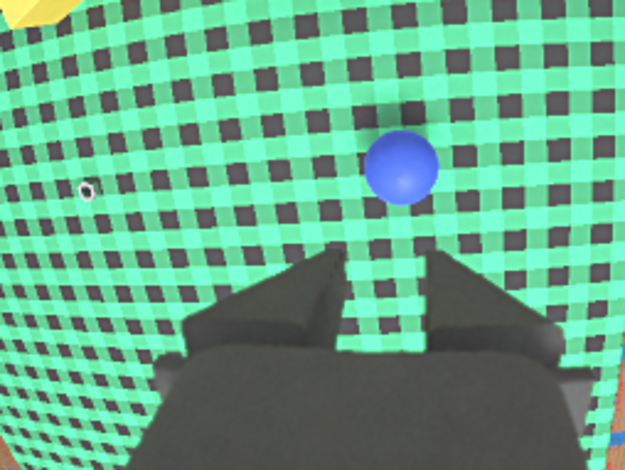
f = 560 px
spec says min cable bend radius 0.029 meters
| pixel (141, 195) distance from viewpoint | 0.35 meters |
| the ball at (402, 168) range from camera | 0.27 meters |
